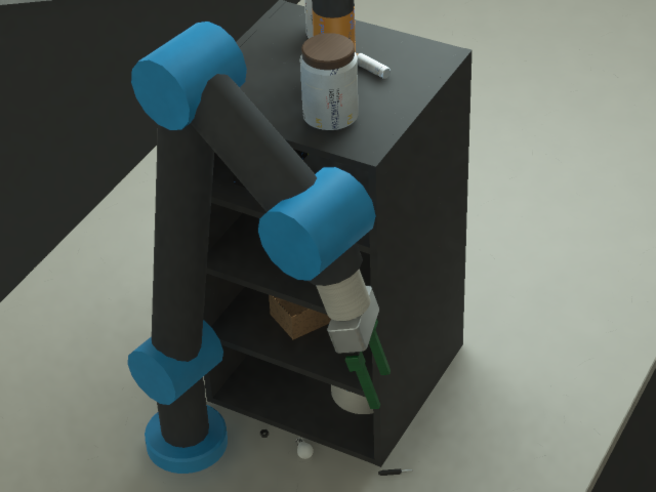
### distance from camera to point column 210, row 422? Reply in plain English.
Along the camera's viewing axis, point column 210, row 422 is 8.4ft out.

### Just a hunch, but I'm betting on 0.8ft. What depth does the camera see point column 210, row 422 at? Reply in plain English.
The distance from the camera to point column 210, row 422 is 8.4ft.

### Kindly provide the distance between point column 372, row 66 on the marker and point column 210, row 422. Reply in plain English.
The direct distance between point column 372, row 66 on the marker and point column 210, row 422 works out to 2.2ft.

